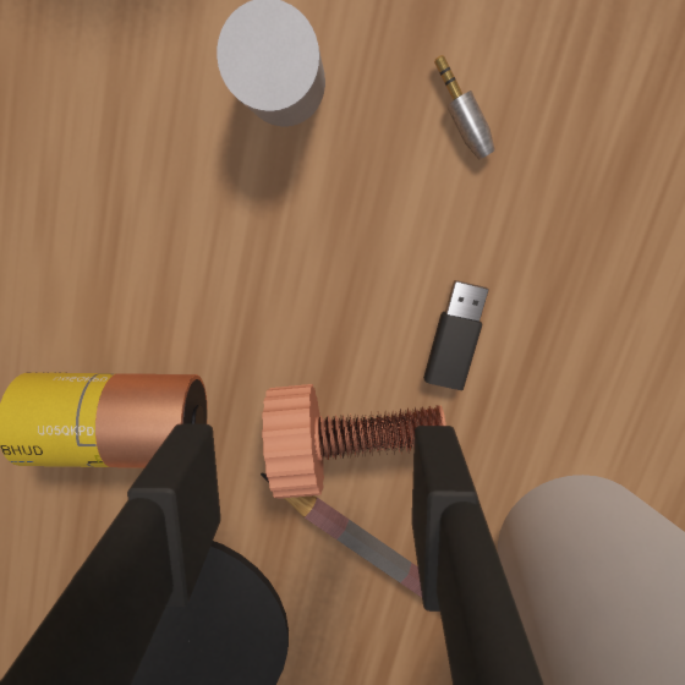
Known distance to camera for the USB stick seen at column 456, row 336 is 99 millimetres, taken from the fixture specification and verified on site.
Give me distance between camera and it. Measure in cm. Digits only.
9.9

